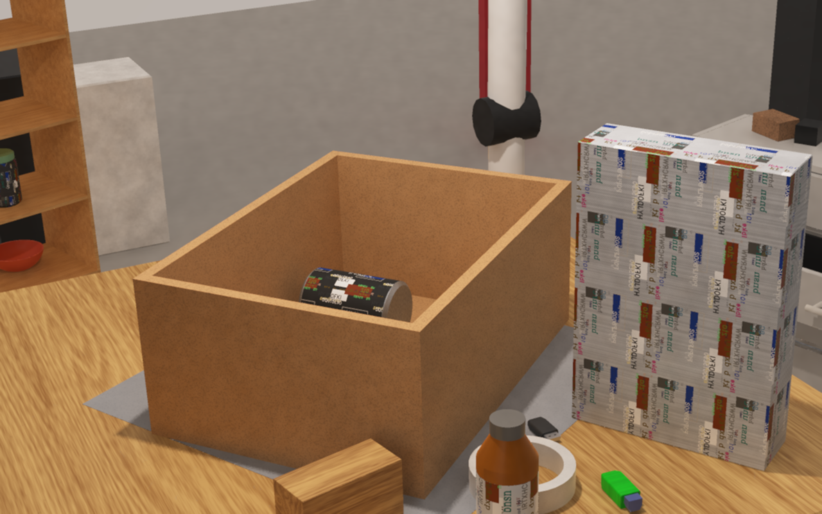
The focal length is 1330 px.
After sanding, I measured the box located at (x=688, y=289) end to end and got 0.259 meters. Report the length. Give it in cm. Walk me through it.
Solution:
True span ≈ 25.9 cm (as stated)
So the length is 25.9 cm.
